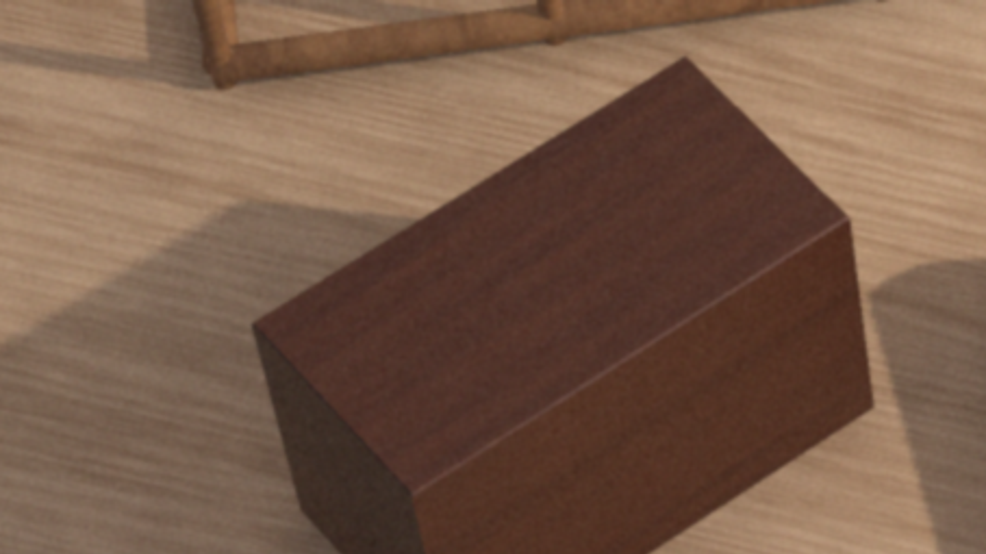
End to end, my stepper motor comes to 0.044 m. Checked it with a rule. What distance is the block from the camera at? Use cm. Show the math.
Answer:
Real size ≈ 9.7 cm
Edges: (316, 525), (824, 195)
Size in pixels = √((824 − 316)² + (525 − 195)²) = 606 px
Focal length ≈ 5990 px
Distance = focal length × real size ÷ size in pixels = 5990 × 9.7 ÷ 606 = 95.9 cm
